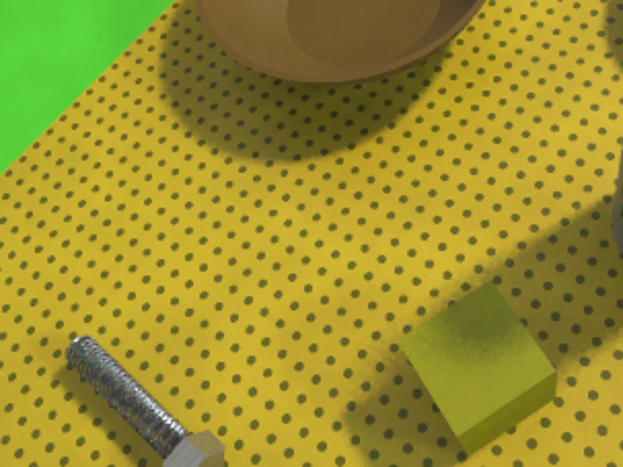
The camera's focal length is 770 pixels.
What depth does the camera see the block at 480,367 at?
9.1 inches
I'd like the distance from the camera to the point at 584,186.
11.2 inches
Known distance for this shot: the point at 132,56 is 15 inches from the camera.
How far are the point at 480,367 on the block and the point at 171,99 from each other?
7.8 inches
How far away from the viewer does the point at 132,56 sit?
15 inches
